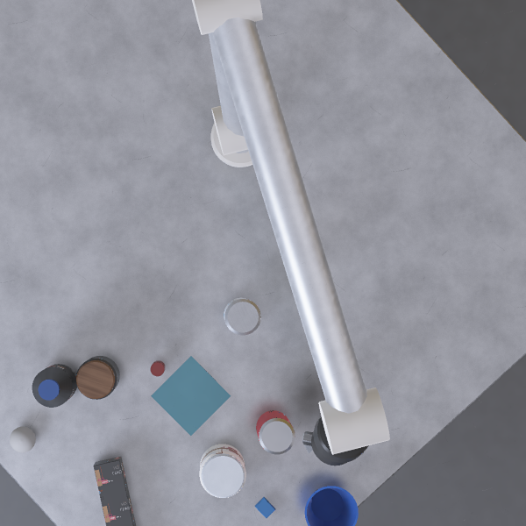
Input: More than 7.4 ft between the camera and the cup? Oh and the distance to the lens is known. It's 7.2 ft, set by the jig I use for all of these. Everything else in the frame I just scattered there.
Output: nope
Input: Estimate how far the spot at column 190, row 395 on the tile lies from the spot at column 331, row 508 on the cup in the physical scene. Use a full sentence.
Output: In the real scene, the spot at column 331, row 508 on the cup and the spot at column 190, row 395 on the tile are separated by 0.9 ft, point to point.
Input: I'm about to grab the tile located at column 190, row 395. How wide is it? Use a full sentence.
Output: In reality, the tile located at column 190, row 395 is 0.3 ft wide.
